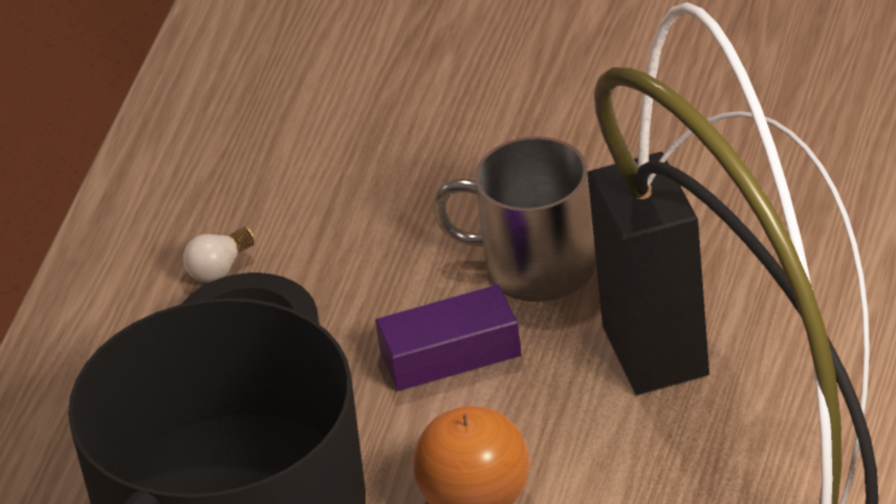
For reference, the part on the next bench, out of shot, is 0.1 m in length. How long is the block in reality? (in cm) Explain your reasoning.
Depth ~ 292.7 cm
Edges: (383, 356), (515, 318)
Apparent size = sqrt((515 - 383)**2 + (356 - 318)**2) = 137 px
Focal length ~ 3980 px
Real size = depth * apparent size / focal length = 292.7 * 137 / 3980 = 10.1 cm
